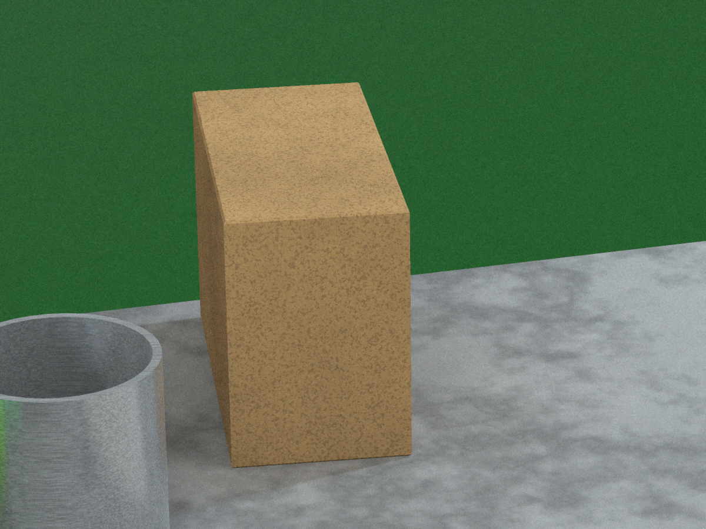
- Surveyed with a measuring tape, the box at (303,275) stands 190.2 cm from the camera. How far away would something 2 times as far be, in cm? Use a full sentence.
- Going by the figure you gave, it's 380.4 cm.
